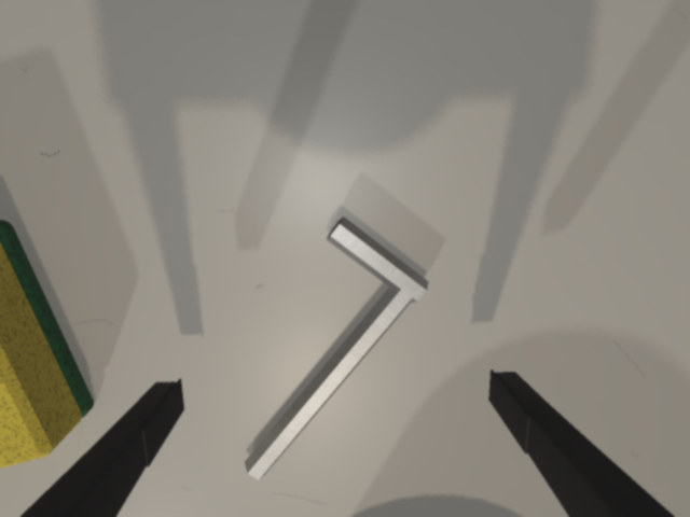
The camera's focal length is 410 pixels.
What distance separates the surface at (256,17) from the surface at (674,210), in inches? 5.5 inches
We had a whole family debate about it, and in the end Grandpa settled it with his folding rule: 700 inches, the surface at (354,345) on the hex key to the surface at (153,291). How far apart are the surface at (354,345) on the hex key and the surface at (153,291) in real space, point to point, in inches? I think there's been a mix-up: it looks like 2.5 inches, not 700 inches.
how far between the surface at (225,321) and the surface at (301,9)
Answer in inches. 3.7 inches
